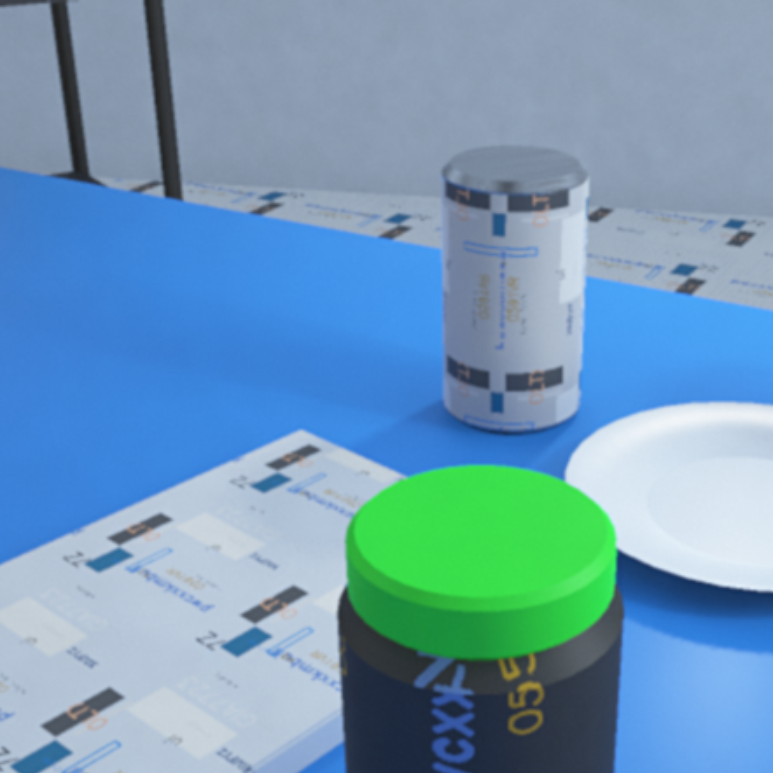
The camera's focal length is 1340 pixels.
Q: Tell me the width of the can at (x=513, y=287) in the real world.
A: 2.5 in
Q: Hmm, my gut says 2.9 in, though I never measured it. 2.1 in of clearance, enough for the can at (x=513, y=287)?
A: no
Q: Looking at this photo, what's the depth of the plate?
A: 22.5 in
